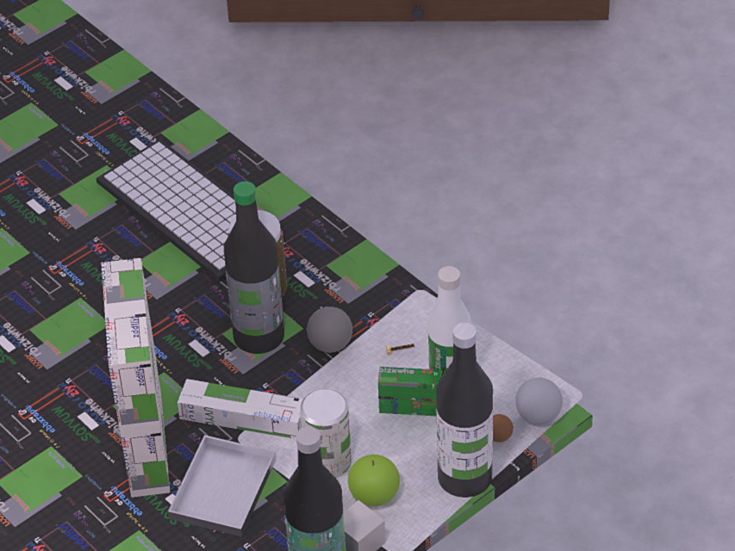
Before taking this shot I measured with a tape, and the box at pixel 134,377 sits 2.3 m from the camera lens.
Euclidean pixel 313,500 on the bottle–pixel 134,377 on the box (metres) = 0.2
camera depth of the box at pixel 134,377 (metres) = 2.3
